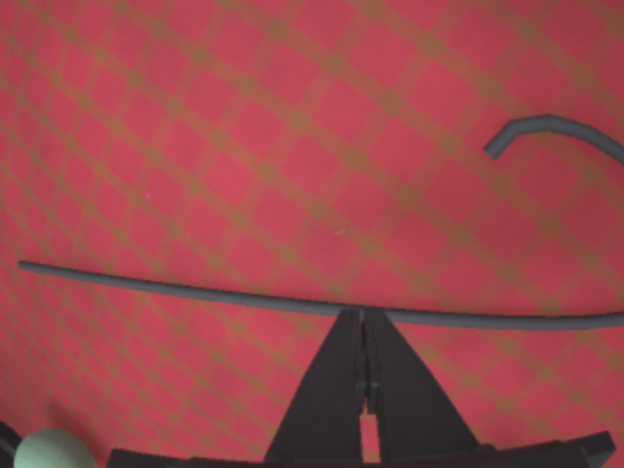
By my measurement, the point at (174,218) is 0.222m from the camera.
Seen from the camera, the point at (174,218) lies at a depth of 0.222m.
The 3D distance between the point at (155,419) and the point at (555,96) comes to 0.341m.
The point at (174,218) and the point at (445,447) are 0.179m apart.
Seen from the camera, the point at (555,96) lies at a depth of 0.149m.
